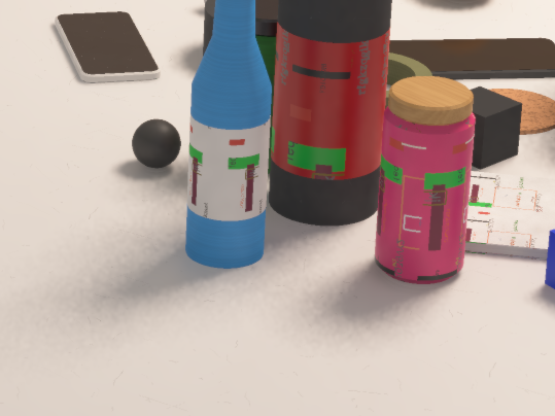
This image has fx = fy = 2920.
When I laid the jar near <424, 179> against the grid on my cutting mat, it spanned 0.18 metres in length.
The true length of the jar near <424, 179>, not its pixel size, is 0.18 metres.
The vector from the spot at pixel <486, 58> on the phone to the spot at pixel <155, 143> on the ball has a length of 0.44 metres.
